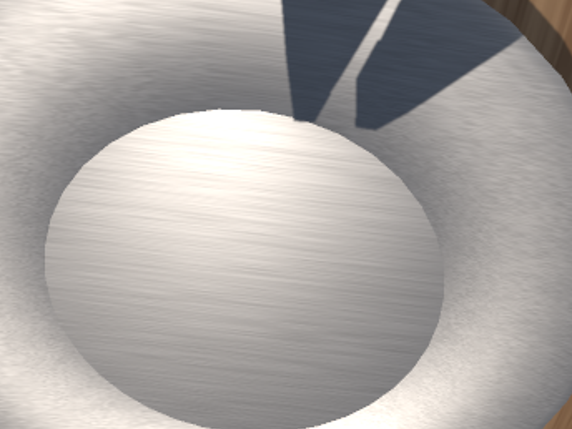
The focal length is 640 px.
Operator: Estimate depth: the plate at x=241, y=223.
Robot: 0.193 m
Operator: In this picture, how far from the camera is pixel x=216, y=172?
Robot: 0.185 m
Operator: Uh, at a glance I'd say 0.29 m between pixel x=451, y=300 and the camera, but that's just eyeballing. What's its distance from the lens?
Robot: 0.202 m
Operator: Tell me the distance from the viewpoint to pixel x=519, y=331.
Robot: 0.199 m
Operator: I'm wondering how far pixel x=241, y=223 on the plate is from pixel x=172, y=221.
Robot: 0.021 m
